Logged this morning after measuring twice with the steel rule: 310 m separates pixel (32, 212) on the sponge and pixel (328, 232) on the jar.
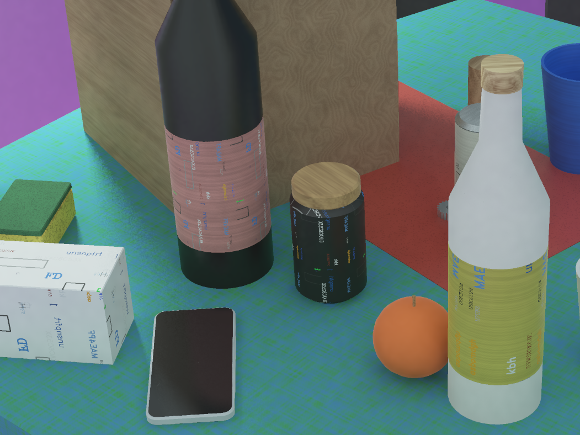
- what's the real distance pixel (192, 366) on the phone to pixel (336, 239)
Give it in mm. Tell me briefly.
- Estimated: 166 mm.
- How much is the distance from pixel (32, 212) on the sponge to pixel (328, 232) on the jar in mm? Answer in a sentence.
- I think there's been a mix-up: it looks like 312 mm, not 310 m.
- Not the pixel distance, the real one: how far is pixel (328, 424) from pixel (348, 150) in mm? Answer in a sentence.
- They're about 383 mm apart.
